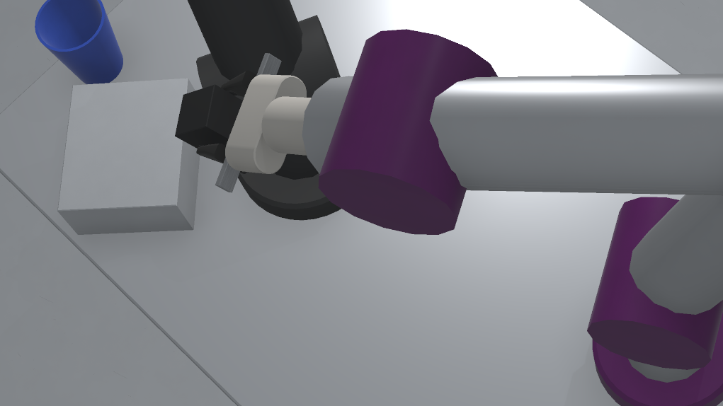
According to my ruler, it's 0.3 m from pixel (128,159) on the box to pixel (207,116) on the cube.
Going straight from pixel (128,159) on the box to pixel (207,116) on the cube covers 0.3 m.
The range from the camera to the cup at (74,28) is 1.5 m.
